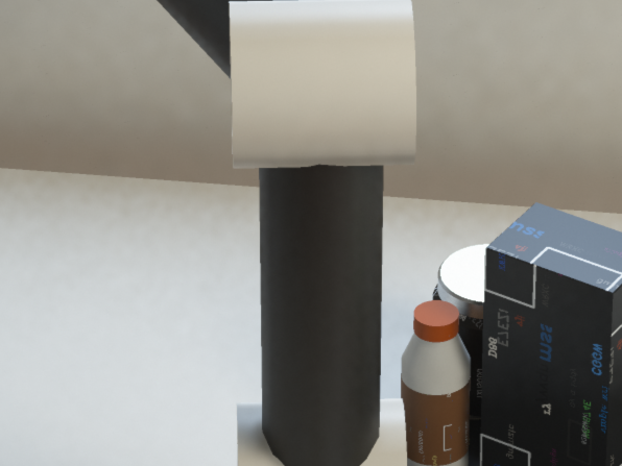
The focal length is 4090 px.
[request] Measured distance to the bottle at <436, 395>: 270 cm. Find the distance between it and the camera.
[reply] 270 cm.
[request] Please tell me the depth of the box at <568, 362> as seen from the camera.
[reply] 264 cm.
